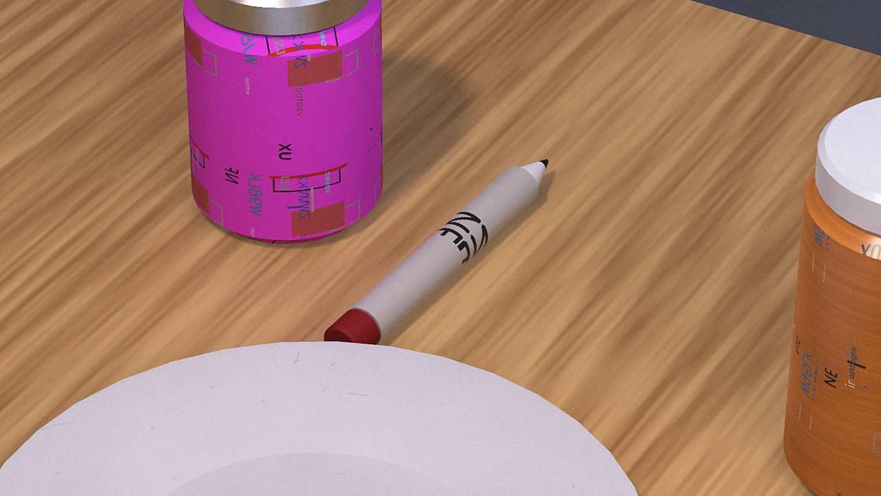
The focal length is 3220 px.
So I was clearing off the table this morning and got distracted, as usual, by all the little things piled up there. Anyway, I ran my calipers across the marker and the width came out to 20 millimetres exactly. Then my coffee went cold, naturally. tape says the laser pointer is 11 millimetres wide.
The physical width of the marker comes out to 20 millimetres.
